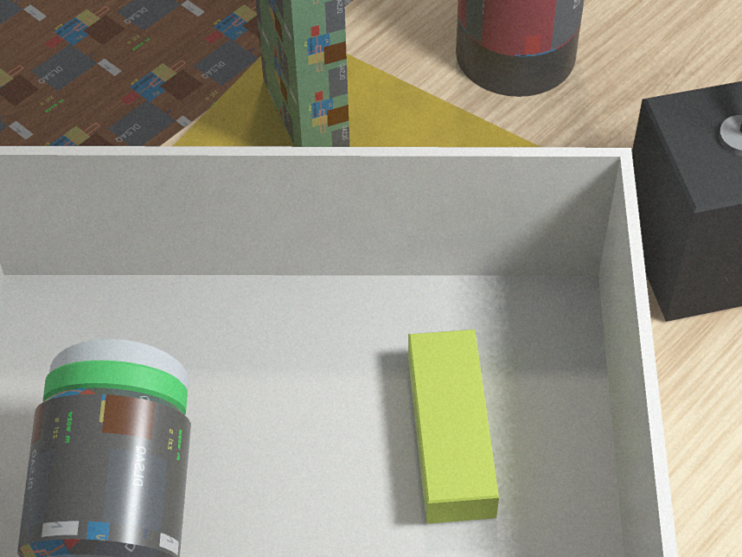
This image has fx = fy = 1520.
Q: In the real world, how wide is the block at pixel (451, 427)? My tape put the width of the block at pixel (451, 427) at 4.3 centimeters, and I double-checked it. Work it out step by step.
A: Real size = 4.3 cm, as given
Answer: 4.3 cm
